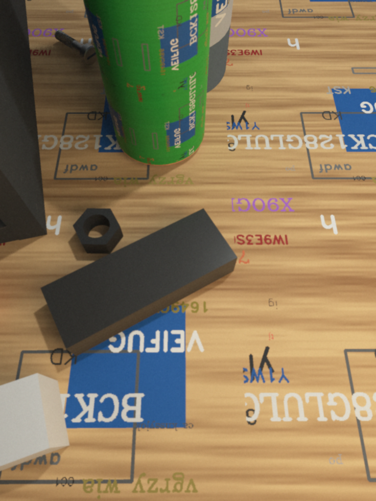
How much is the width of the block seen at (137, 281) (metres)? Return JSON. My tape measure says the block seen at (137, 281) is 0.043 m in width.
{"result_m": 0.043}
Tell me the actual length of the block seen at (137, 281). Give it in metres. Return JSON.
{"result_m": 0.105}
